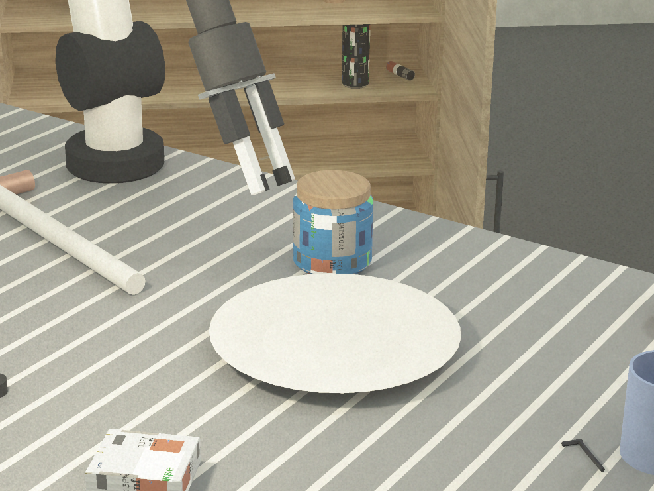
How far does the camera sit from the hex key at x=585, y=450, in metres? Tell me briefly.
About 1.3 m from the camera.

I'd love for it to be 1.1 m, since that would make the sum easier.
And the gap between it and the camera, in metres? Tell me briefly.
1.3 m, roughly.

